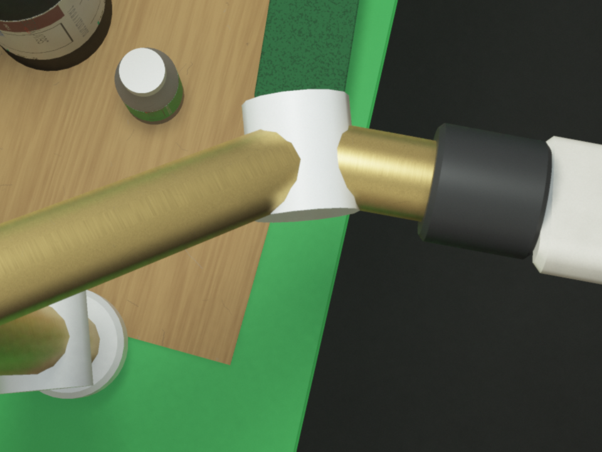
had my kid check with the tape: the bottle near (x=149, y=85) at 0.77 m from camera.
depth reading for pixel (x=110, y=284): 0.828 m
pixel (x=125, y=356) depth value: 0.817 m
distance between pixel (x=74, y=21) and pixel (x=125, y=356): 0.179 m
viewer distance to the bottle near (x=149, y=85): 0.77 m
